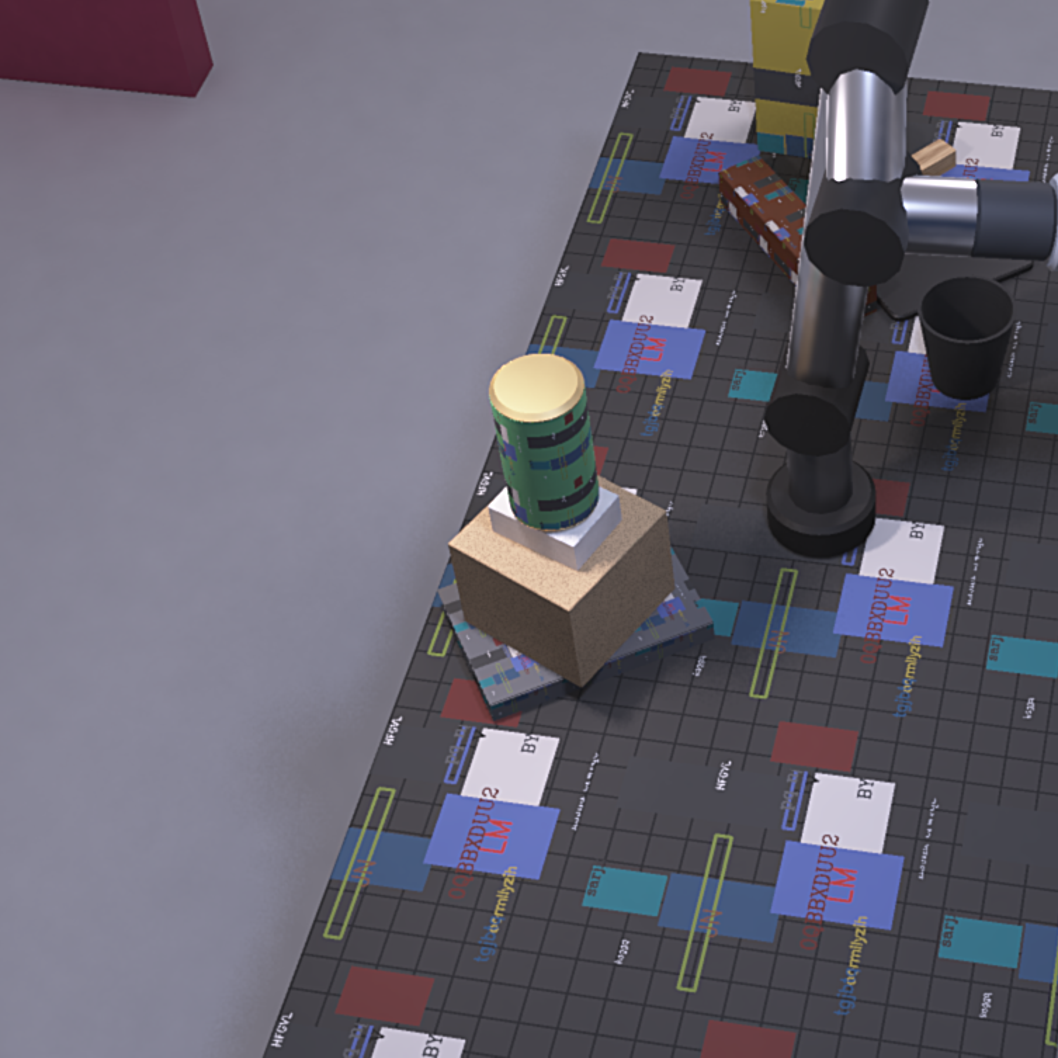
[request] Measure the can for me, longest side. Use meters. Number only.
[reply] 0.13
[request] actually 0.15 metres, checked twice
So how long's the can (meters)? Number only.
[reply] 0.15
